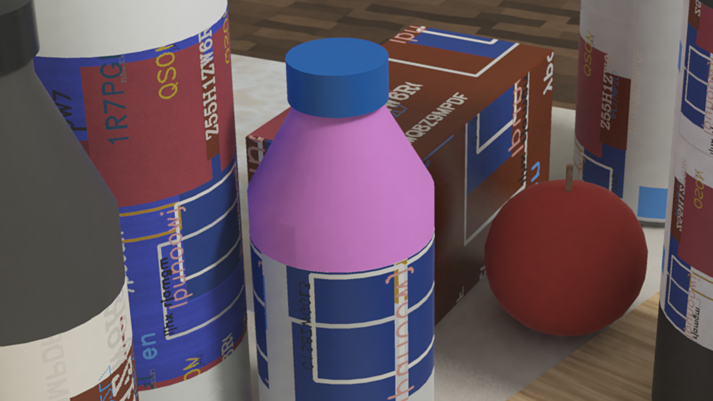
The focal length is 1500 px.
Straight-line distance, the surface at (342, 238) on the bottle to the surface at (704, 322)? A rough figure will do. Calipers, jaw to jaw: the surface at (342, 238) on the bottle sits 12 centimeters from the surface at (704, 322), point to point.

12 centimeters

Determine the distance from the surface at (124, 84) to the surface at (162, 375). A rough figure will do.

approximately 9 centimeters

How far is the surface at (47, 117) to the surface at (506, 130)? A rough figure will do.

approximately 26 centimeters

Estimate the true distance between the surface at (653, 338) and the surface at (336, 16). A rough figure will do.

approximately 290 centimeters

